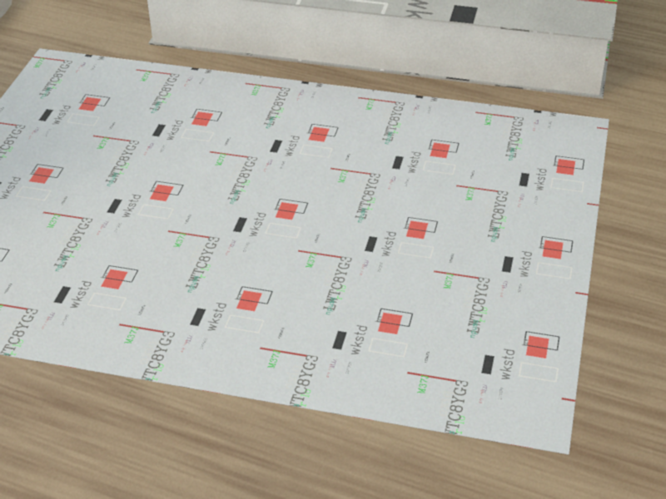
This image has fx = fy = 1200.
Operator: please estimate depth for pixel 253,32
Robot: 62 cm
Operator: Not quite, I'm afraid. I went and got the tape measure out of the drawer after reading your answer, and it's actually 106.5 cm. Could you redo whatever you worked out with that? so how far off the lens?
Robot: 106.5 cm
